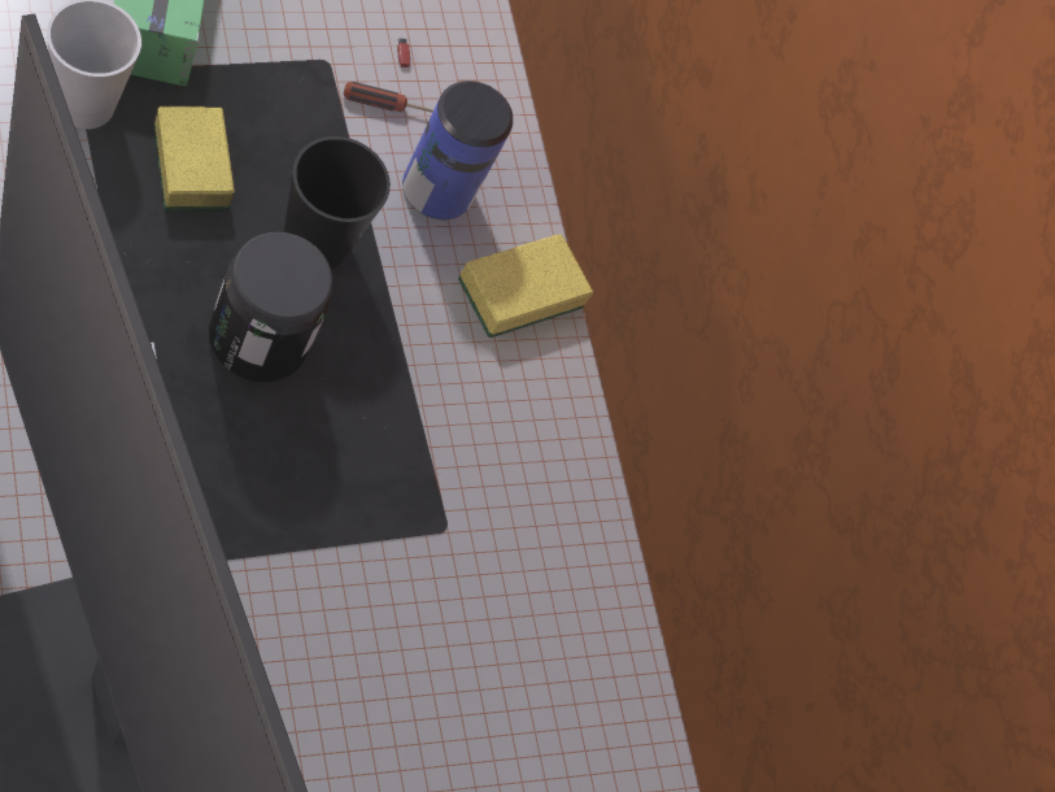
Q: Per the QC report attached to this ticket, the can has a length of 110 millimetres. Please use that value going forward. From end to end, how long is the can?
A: 110 millimetres
